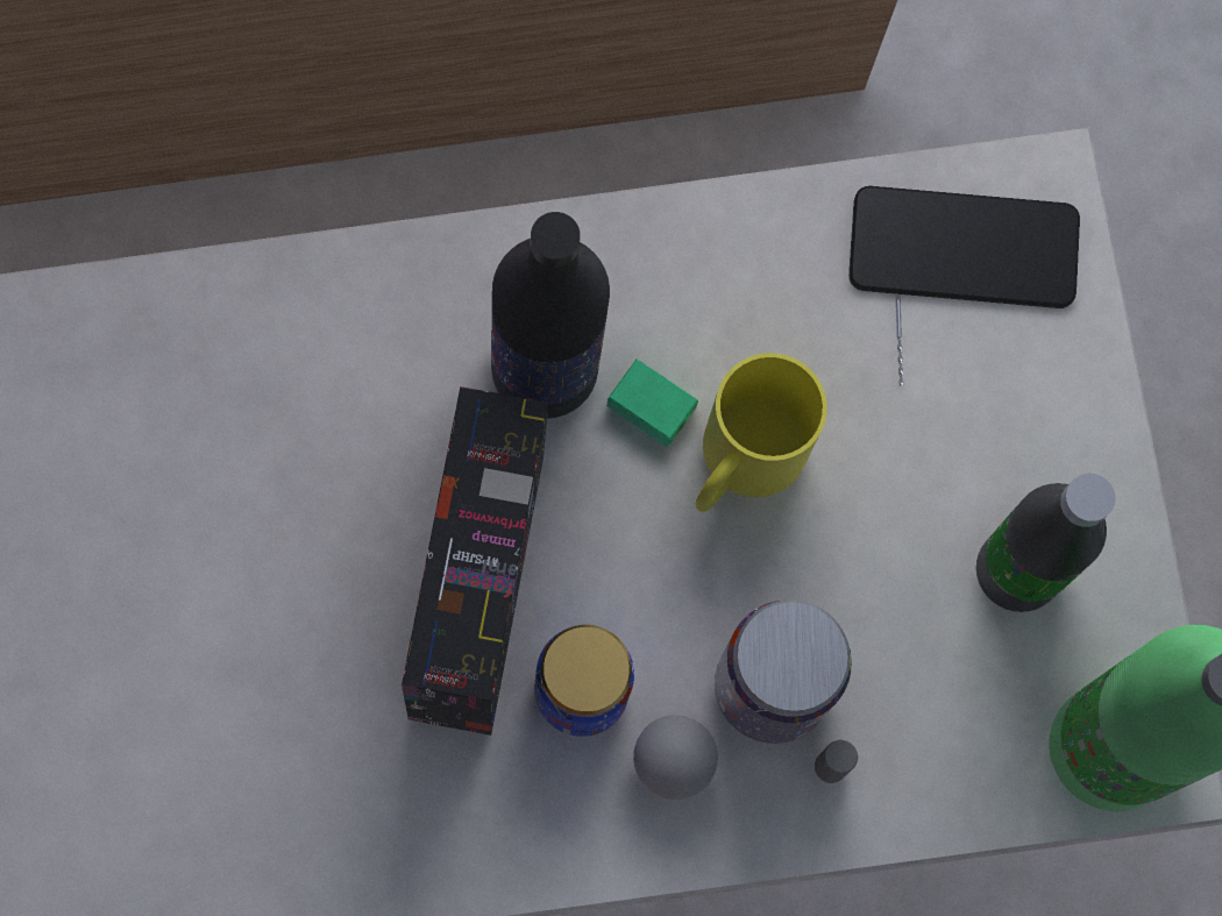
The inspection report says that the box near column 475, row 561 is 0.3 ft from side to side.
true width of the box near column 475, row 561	0.3 ft.
